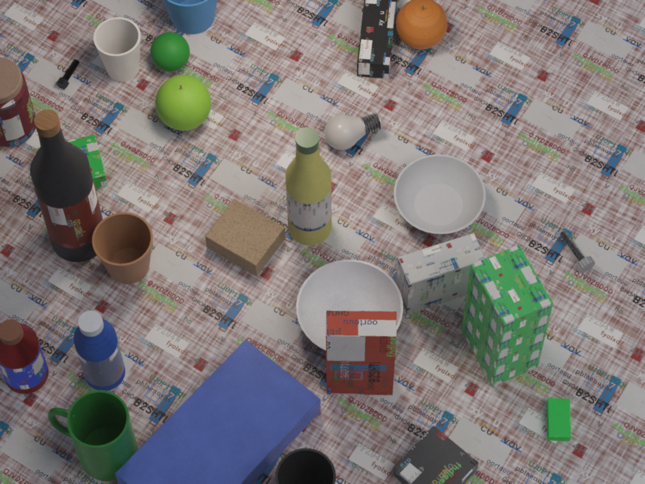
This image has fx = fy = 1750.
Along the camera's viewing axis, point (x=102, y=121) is 2.49 m out.
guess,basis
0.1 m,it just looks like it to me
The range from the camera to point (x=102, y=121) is 2.49 m.
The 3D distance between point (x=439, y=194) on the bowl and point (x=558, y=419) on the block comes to 0.37 m.
